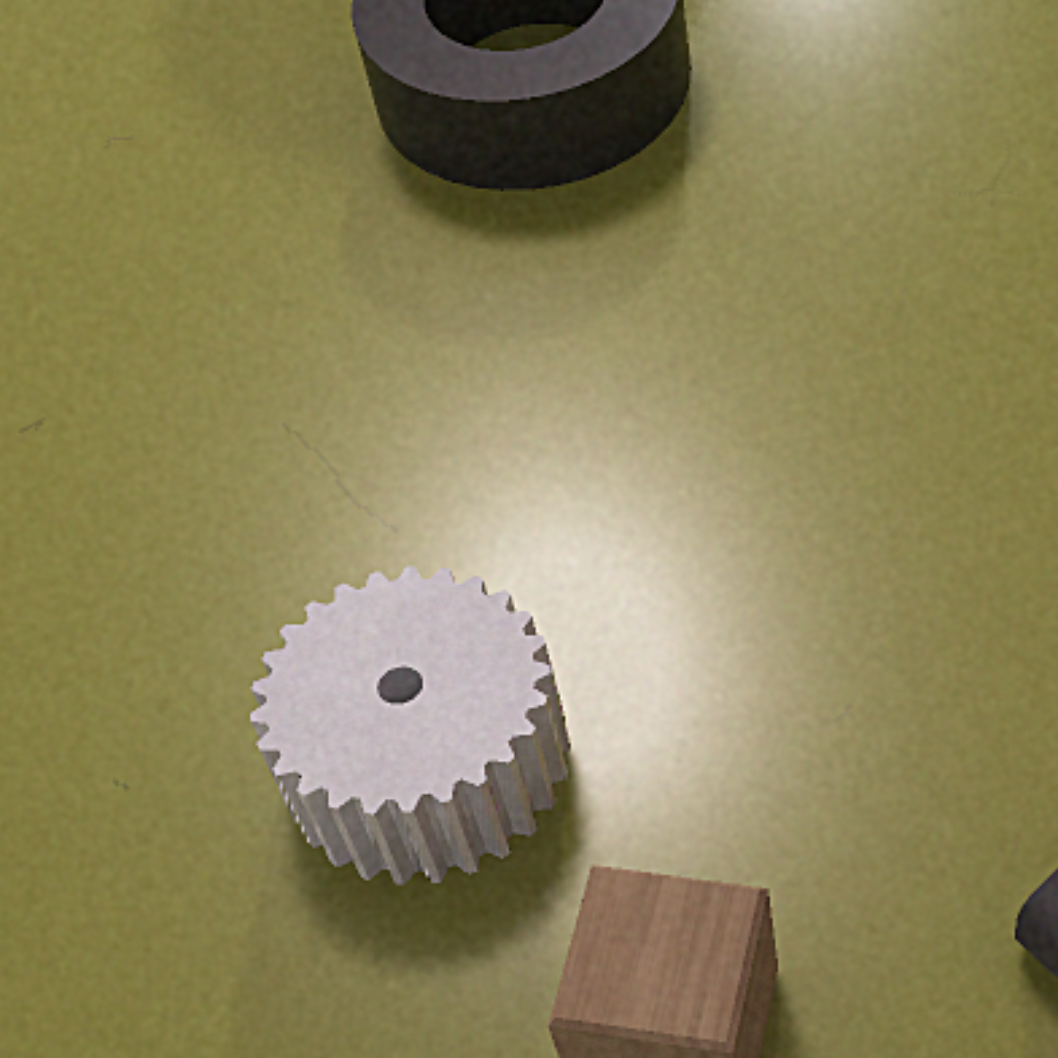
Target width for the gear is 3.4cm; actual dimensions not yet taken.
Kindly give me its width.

3.9cm.

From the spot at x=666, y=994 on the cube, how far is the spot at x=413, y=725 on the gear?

5.6cm.

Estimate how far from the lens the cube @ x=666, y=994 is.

24.7cm.

